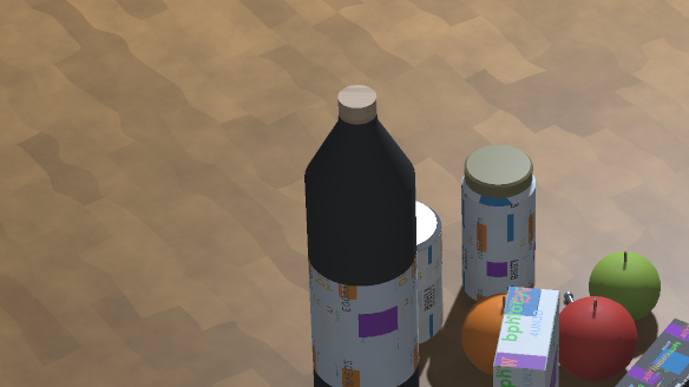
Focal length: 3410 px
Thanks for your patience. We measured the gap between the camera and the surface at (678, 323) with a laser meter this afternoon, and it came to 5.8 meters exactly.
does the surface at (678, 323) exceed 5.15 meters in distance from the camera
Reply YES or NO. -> YES
